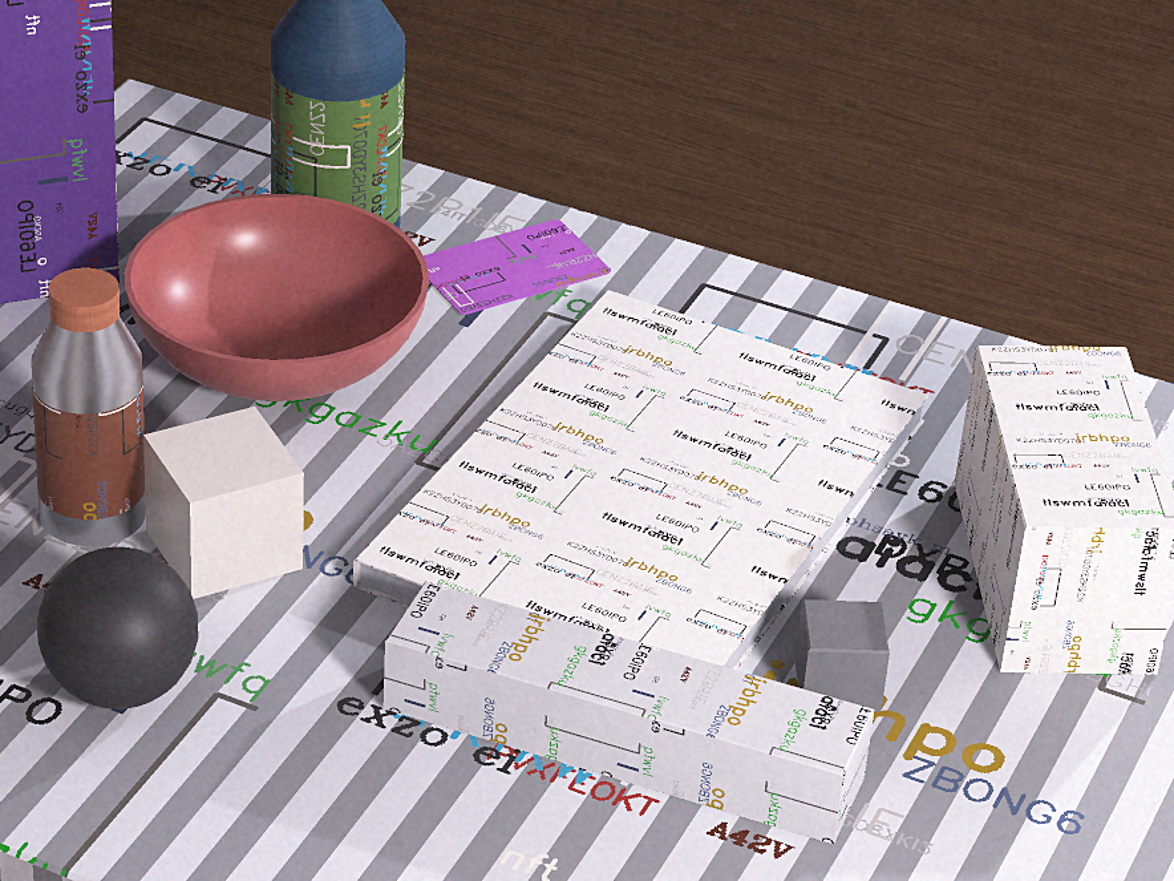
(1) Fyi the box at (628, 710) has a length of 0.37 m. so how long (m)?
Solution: 0.37 m.
